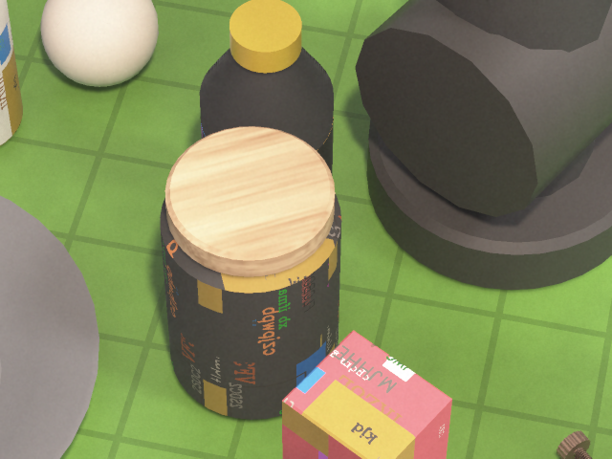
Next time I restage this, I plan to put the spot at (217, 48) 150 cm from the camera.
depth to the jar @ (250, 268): 88.2 cm
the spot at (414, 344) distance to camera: 99.8 cm
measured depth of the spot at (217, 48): 110.3 cm
